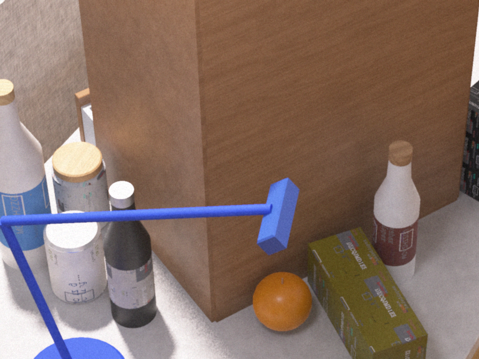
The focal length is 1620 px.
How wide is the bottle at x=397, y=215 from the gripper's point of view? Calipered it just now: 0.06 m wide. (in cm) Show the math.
Physical size = 6.0 cm (from the question)
There's nothing to calculate: the width is 6.0 cm.
